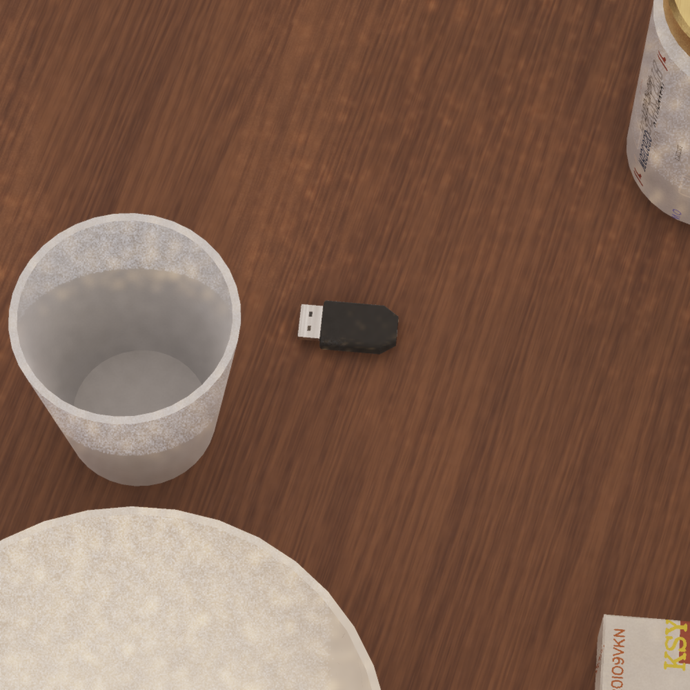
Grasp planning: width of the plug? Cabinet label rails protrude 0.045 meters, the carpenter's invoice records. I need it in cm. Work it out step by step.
Distance from the camera ≈ 110.8 cm
Edges: (345, 350), (350, 302)
Size in the image = sqrt((350 - 345)^2 + (350 - 302)^2) = 48 px
Focal length ≈ 2820 px
Physical size = distance from the camera * size in the image / focal length = 110.8 * 48 / 2820 = 1.9 cm
